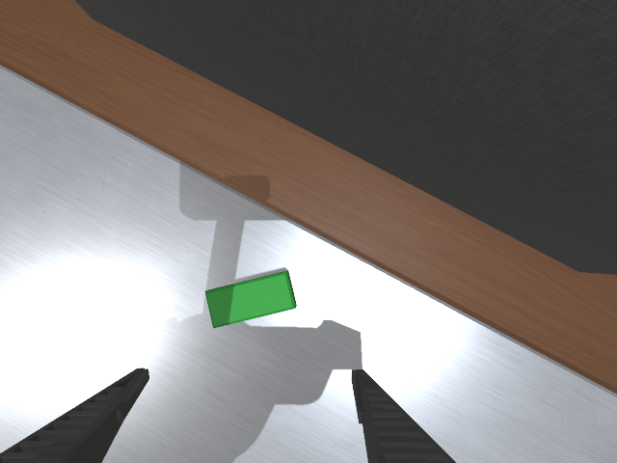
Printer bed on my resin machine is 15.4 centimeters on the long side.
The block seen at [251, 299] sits 21.5 centimeters from the camera.
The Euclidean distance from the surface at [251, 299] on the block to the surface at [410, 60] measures 46.1 centimeters.
